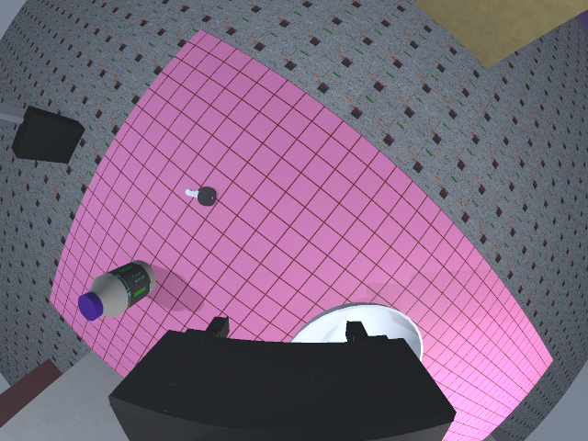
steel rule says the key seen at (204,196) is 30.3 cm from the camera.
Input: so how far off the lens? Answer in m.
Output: 0.303m
